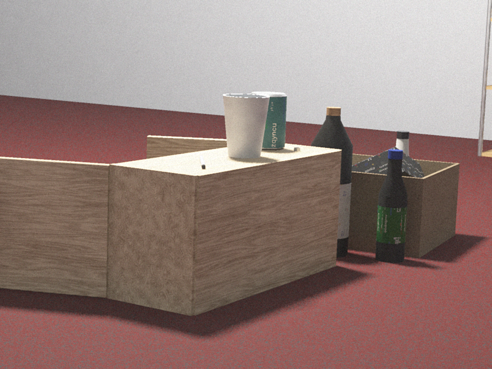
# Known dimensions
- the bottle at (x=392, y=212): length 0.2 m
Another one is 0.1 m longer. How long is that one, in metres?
0.3 m.

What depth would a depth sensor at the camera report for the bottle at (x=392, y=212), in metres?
2 m.

